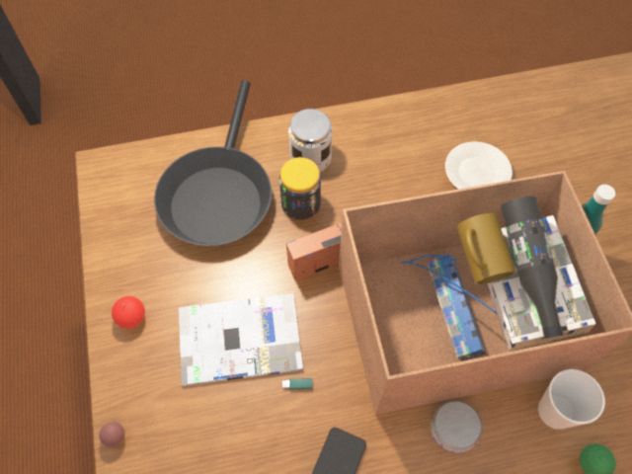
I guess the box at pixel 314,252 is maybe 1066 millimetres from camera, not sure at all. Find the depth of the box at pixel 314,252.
Roughly 1194 millimetres.
